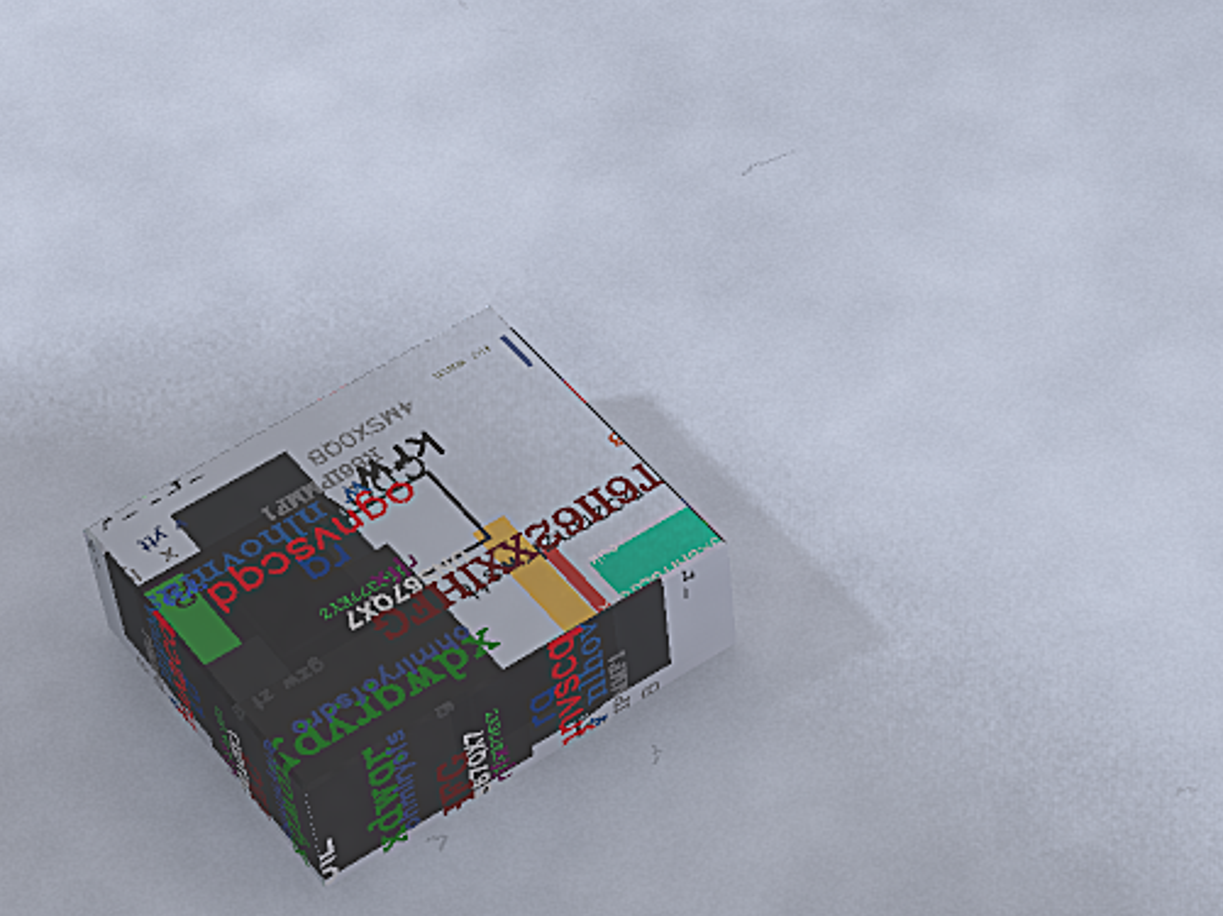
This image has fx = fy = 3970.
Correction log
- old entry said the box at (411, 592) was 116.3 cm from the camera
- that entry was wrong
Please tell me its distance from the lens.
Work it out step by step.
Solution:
Physical size ~ 8.9 cm
Edge pixels: (188, 719), (634, 452)
Apparent size = sqrt((634 - 188)**2 + (719 - 452)**2) = 520 px
Distance from the camera = focal length * physical size / apparent size = 3970 * 8.9 / 520 = 67.9 cm
